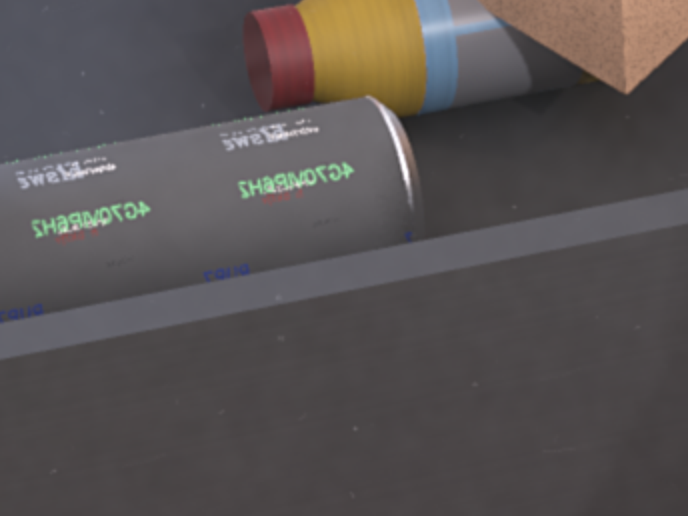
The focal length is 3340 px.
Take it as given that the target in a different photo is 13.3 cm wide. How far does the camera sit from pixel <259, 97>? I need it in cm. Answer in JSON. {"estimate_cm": 99.4}
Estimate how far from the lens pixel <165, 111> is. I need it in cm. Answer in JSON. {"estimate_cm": 100.9}
